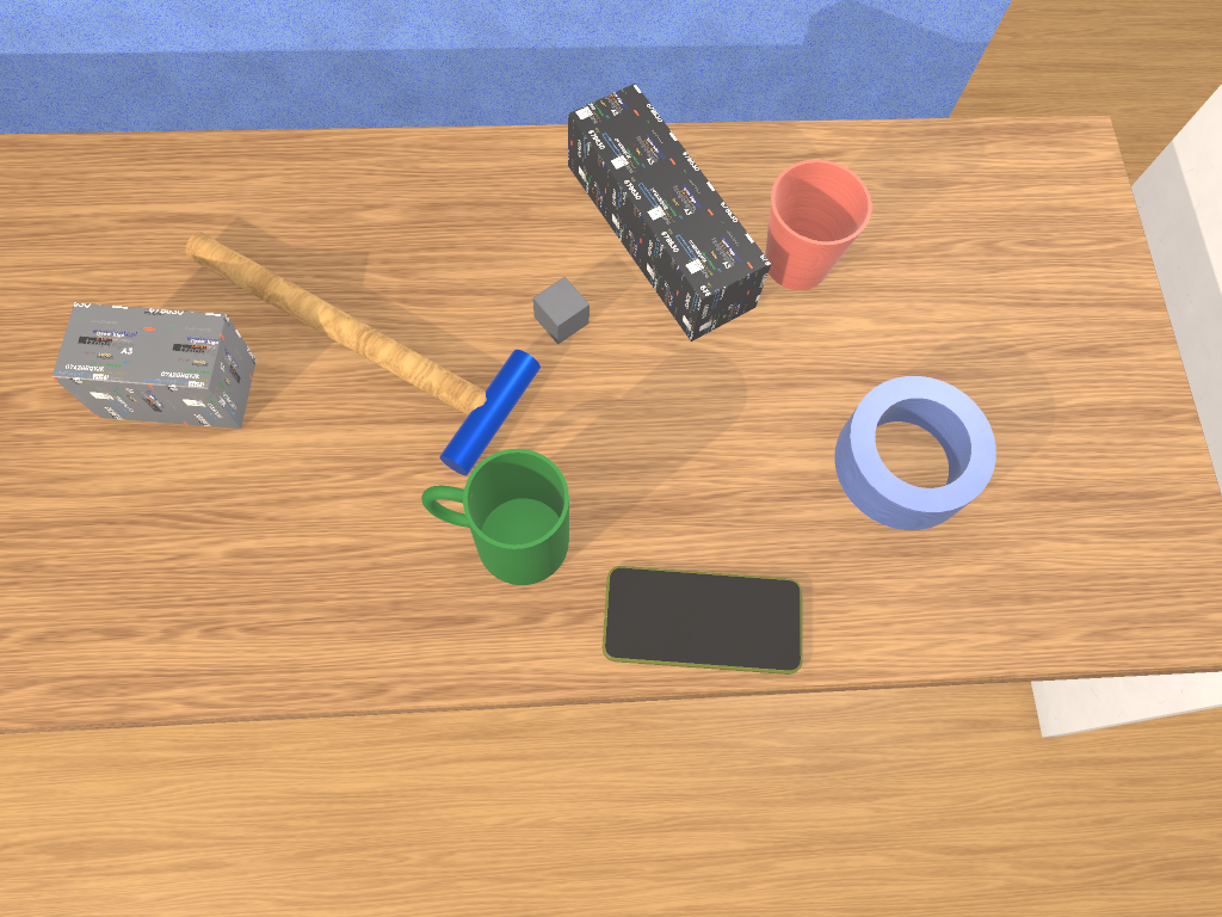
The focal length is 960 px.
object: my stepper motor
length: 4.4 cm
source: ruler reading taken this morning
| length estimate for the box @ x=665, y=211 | 22.1 cm |
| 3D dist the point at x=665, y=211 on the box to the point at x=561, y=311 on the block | 11.8 cm |
